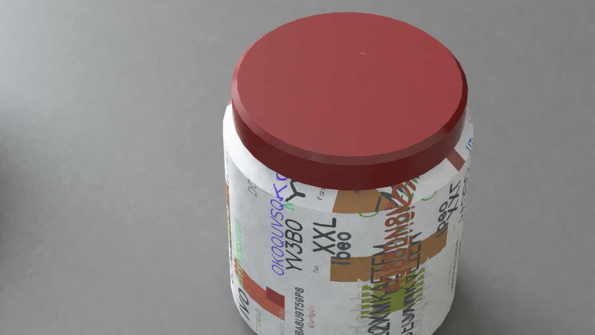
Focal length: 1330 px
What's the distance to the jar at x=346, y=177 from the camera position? approx. 16.6 inches
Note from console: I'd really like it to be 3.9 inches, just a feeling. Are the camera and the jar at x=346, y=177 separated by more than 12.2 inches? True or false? true
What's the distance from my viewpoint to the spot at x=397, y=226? approx. 17.2 inches
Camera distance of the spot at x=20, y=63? approx. 24.3 inches
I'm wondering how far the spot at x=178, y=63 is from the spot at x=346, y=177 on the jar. approx. 8.4 inches
